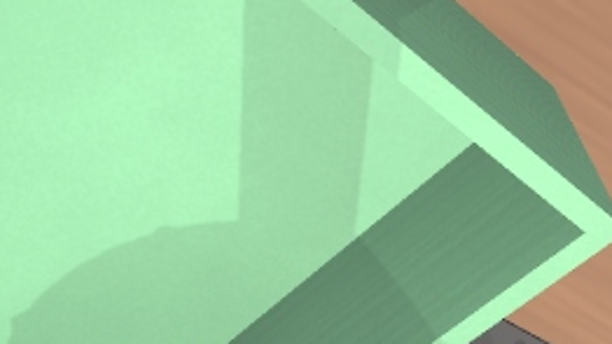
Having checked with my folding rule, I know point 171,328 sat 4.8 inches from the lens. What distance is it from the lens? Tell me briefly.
That's given as 4.8 inches.
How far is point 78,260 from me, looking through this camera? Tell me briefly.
That's 4.5 inches.
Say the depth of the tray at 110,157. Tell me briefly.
Depth: 4.2 inches.
